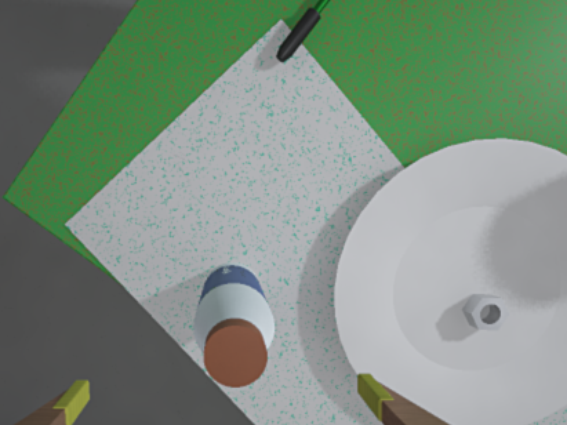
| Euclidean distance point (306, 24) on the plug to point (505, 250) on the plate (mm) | 232 |
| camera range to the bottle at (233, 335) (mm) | 184 |
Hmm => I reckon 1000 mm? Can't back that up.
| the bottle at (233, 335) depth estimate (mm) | 184 |
